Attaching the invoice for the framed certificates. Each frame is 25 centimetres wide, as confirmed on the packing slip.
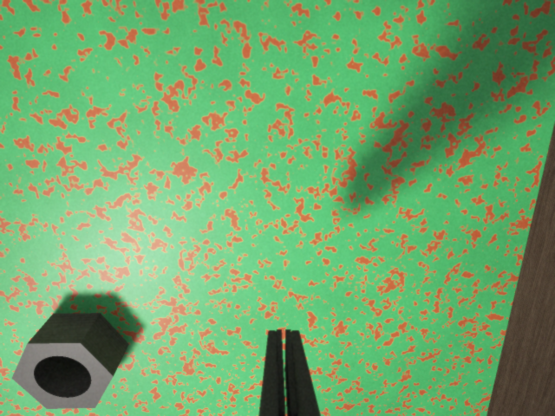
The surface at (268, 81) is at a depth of 13.5 centimetres.
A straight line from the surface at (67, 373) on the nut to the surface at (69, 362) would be 0.6 centimetres long.
